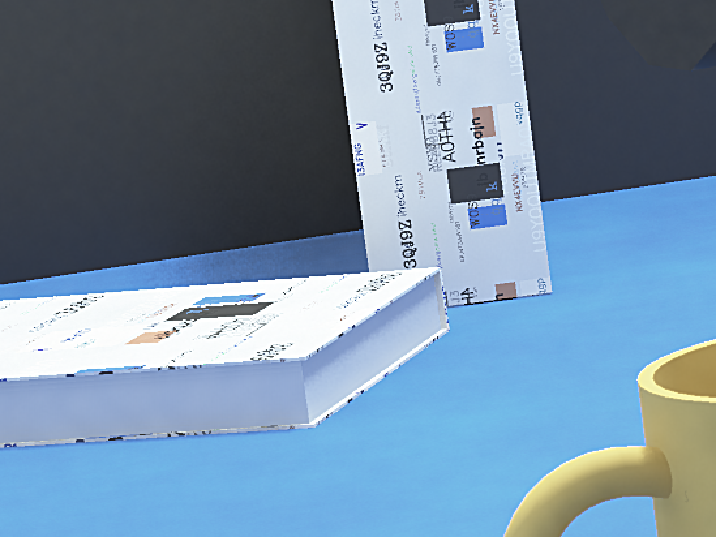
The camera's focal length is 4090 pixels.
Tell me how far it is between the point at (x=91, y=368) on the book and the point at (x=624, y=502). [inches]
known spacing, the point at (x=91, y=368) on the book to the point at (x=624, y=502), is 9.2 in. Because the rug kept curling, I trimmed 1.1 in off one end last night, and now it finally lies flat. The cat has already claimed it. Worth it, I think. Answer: 9.2
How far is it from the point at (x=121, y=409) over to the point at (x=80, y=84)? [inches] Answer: 13.3
